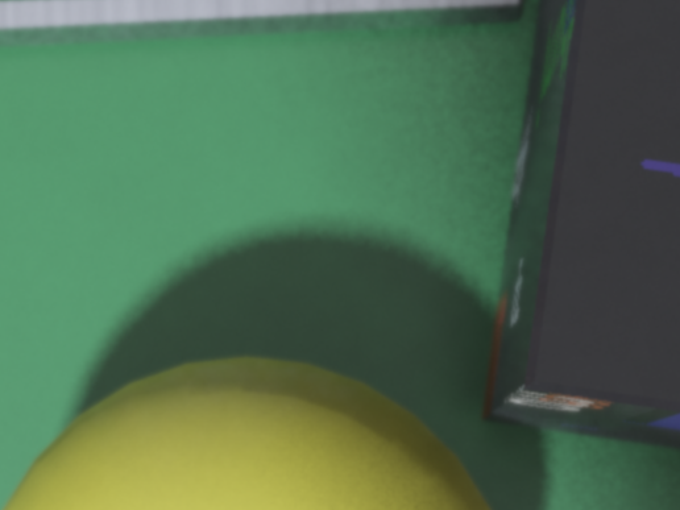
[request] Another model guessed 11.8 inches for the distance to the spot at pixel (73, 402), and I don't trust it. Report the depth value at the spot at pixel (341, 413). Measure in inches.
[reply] 8.4
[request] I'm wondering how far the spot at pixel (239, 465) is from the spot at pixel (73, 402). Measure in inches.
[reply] 2.2
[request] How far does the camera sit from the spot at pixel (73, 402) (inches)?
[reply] 10.1
